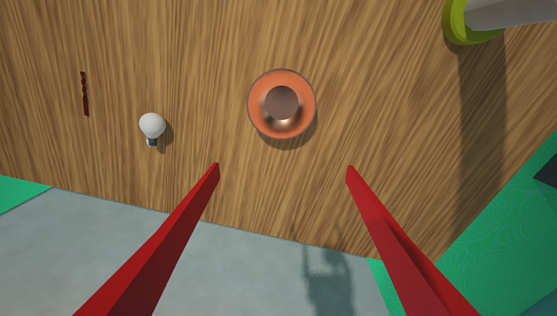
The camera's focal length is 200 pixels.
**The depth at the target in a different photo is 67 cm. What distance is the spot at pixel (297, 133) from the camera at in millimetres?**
327 millimetres

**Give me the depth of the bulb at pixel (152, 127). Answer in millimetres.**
326 millimetres

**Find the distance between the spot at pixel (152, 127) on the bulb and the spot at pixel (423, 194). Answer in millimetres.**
524 millimetres

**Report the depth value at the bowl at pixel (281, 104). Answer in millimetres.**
336 millimetres

